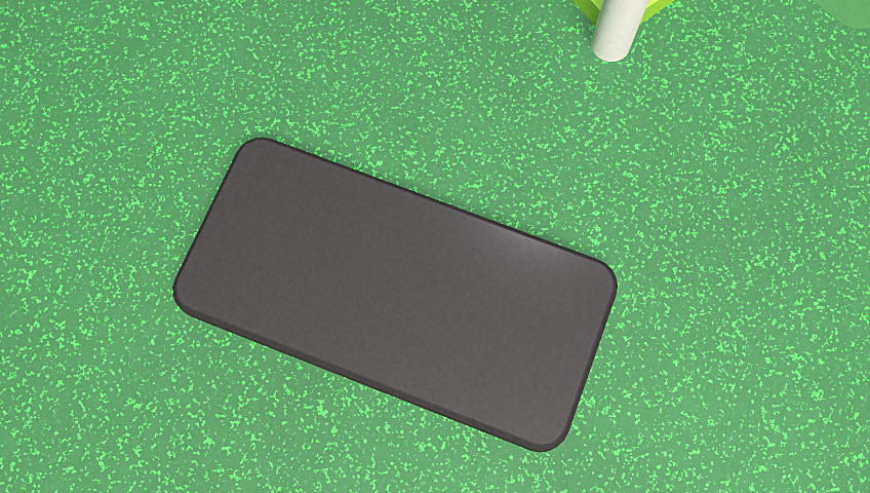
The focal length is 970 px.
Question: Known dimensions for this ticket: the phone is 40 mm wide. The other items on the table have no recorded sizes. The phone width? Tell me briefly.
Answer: 40 mm wide.

